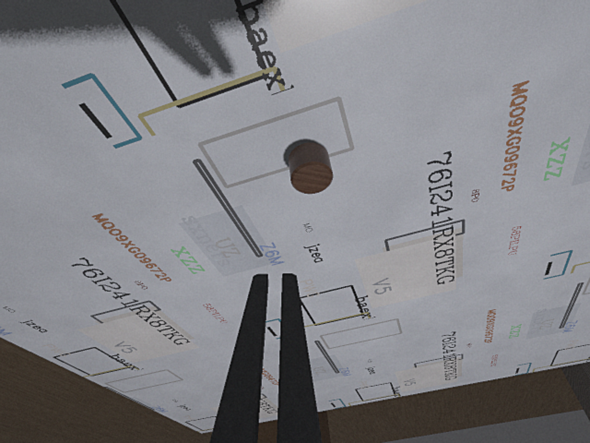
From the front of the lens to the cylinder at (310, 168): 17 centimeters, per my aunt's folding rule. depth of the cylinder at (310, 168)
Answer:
That's 17 centimeters.
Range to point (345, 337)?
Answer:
The depth is 33.2 centimeters.
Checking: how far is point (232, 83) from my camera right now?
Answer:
The depth is 15.5 centimeters.
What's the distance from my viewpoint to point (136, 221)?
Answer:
That's 20.8 centimeters.
